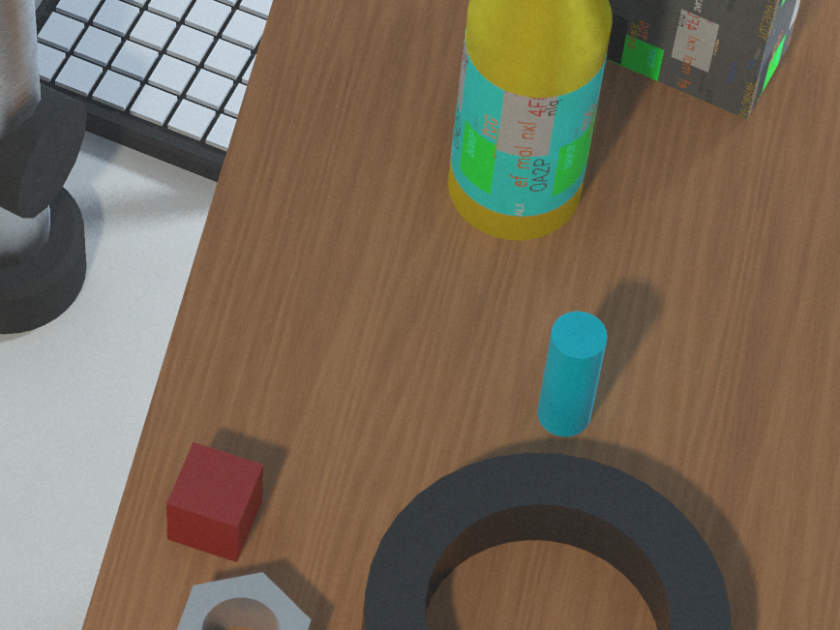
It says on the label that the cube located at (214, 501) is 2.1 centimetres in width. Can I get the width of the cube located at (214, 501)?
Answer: 2.1 centimetres
